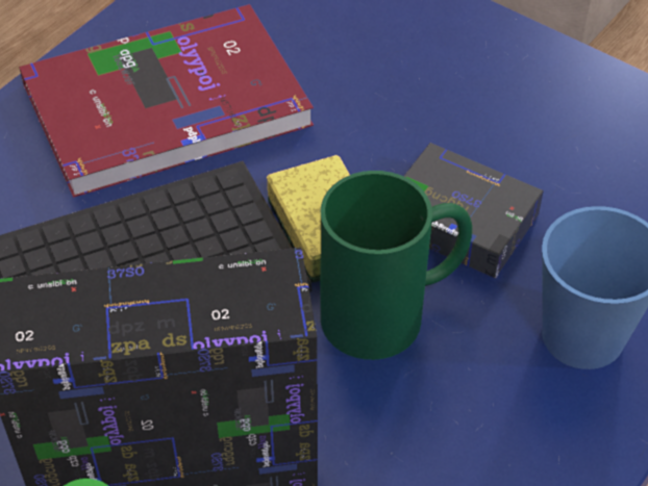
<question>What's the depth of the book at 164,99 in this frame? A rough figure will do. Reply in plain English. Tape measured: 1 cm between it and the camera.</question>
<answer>It looks closer to 1.01m, so I'd double-check that 1 cm.</answer>
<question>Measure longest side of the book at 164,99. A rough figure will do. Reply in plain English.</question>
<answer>I'd say 0.2m.</answer>
